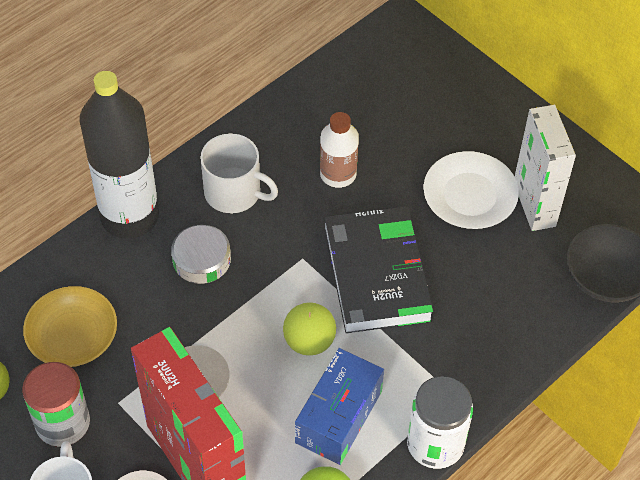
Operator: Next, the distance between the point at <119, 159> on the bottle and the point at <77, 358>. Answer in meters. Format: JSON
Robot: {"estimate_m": 0.29}
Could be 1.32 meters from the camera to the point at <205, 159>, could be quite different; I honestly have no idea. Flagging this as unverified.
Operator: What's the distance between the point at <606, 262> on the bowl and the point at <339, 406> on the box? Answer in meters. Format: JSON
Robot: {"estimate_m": 0.48}
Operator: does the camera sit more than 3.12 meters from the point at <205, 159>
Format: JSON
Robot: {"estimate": false}
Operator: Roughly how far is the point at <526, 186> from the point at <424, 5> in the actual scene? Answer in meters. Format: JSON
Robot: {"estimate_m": 0.43}
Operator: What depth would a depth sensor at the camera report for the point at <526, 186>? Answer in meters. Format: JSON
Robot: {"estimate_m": 2.04}
